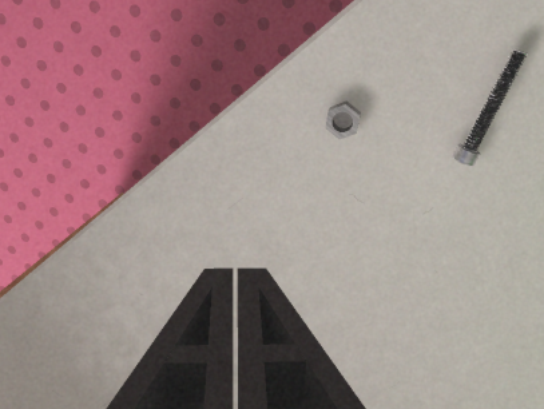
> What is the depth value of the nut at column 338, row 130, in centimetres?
22.3 centimeters
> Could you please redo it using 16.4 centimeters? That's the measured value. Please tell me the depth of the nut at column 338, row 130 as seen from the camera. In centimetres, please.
16.4 centimeters
